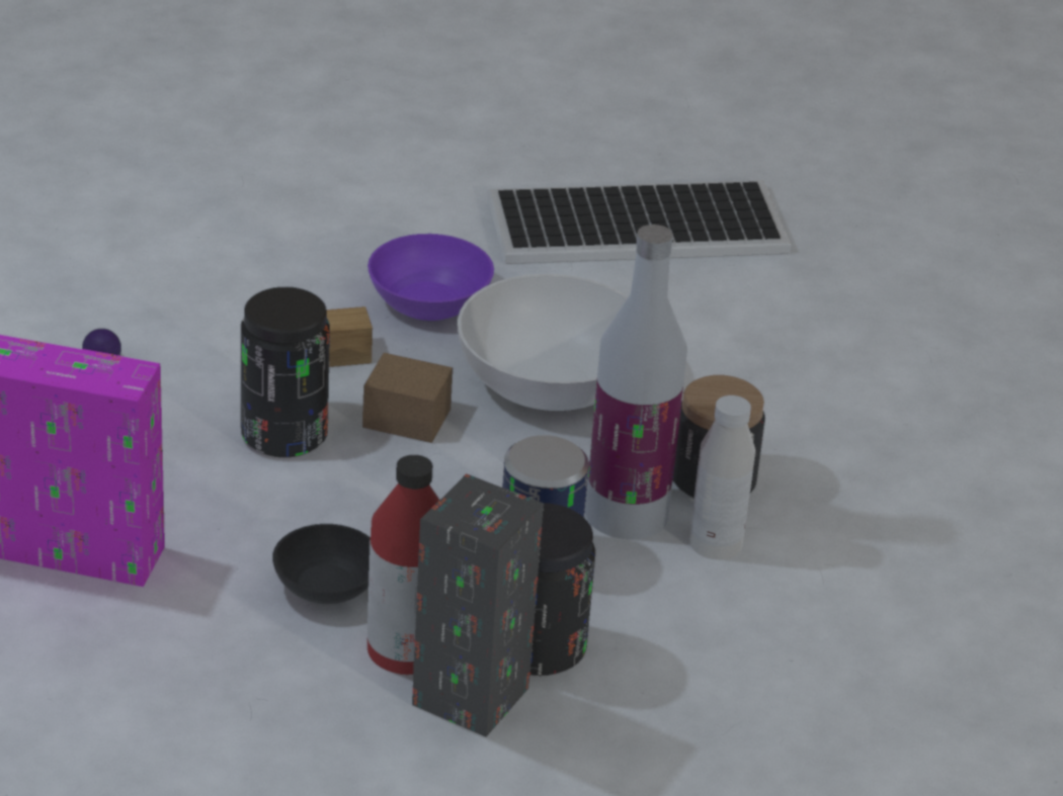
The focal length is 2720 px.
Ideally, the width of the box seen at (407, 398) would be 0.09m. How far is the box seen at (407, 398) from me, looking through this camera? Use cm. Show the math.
Physical span ≈ 8.7 cm
Endpoints: (364, 387), (451, 407)
Span in pixels = √((451 - 364)² + (407 - 387)²) = 89 px
Depth = focal length · physical span / span in pixels = 2720 · 8.7 / 89 = 265.9 cm
